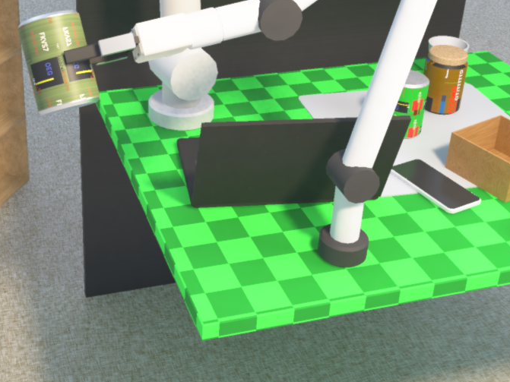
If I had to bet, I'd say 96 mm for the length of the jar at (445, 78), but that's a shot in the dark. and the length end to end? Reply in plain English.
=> 132 mm end to end.
